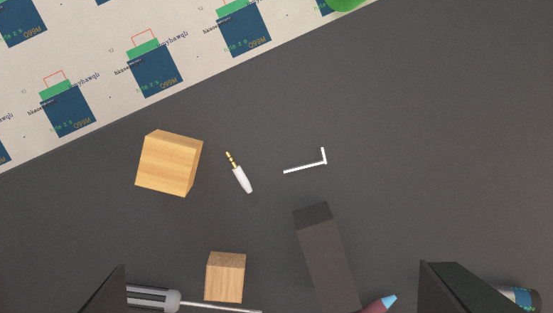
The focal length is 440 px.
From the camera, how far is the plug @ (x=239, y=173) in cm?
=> 33
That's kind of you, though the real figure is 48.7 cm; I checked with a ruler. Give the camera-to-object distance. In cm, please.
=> 48.7
